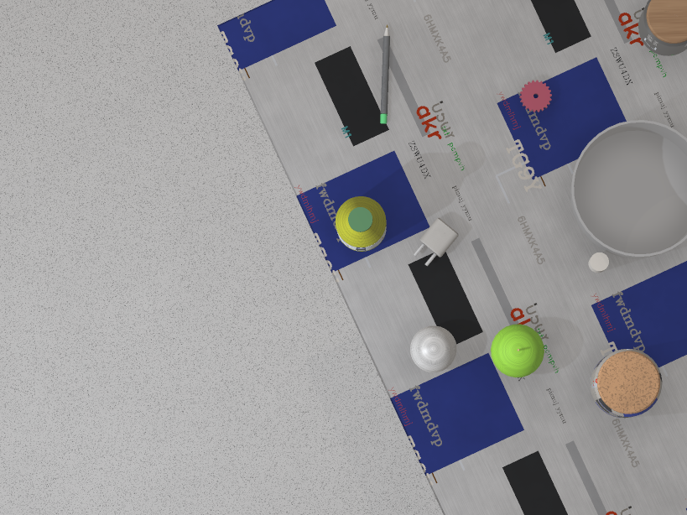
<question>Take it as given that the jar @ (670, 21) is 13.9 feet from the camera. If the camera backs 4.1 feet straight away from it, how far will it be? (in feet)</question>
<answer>18 feet.</answer>
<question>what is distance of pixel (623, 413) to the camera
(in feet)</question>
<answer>Around 13.9 feet.</answer>
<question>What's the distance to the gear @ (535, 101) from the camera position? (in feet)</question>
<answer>Around 14.2 feet.</answer>
